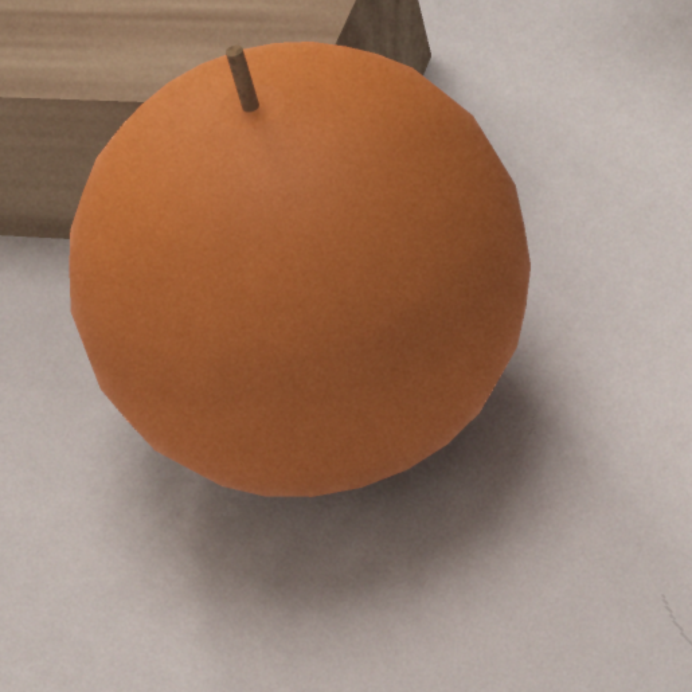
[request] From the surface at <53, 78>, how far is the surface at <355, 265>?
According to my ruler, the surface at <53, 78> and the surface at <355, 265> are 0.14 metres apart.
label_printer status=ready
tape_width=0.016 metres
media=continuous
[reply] 0.14 metres.
